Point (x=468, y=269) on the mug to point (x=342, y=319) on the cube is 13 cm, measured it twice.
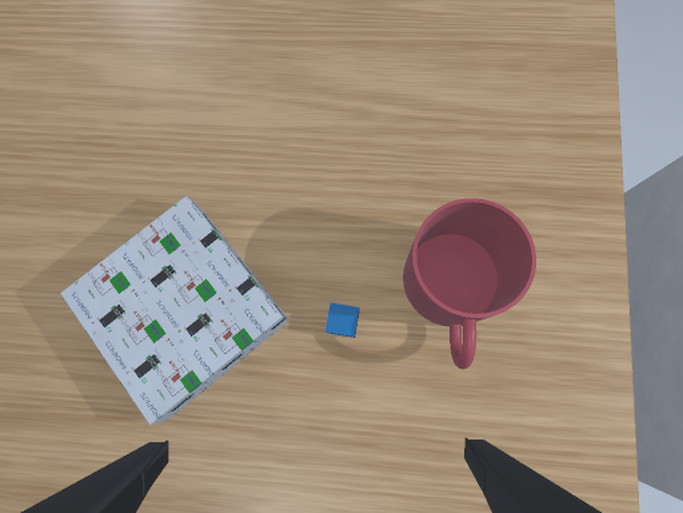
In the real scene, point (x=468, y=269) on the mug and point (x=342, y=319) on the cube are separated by 13 cm, point to point.
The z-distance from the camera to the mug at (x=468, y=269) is 45.4 cm.
